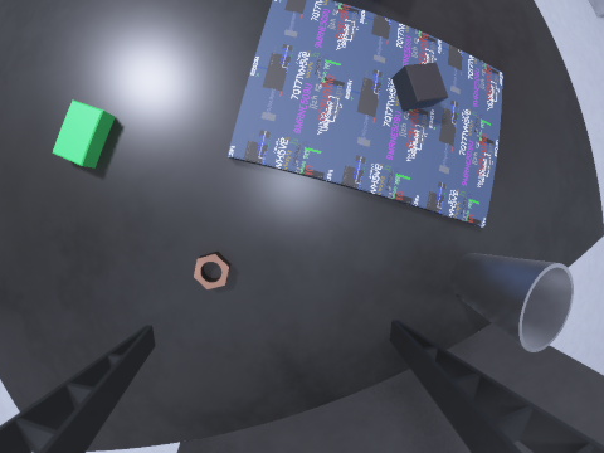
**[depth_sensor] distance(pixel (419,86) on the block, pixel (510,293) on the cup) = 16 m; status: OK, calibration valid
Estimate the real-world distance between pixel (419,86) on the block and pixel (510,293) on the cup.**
It looks closer to 16 cm, so I'd double-check that 16 m.

